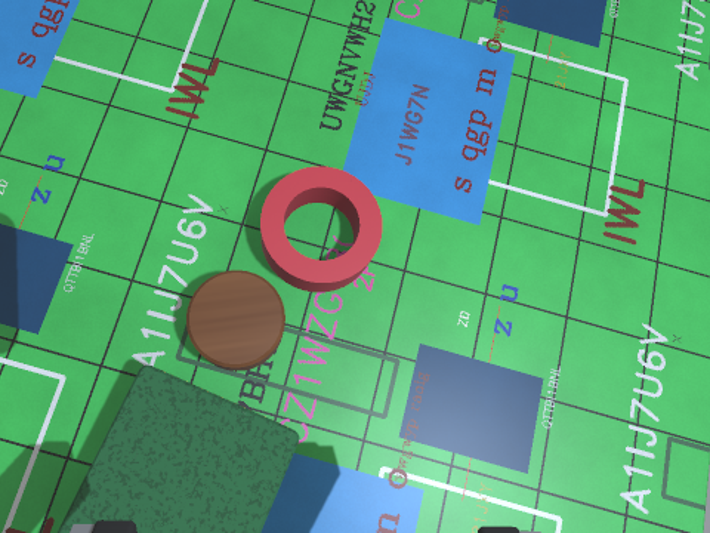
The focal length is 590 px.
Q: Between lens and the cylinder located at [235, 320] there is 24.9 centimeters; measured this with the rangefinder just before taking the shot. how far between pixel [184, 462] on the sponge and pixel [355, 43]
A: 22.6 centimeters
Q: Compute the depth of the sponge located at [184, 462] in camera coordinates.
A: 22.6 centimeters
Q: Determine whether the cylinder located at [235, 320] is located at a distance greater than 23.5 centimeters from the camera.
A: yes
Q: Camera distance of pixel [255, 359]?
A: 24.6 centimeters
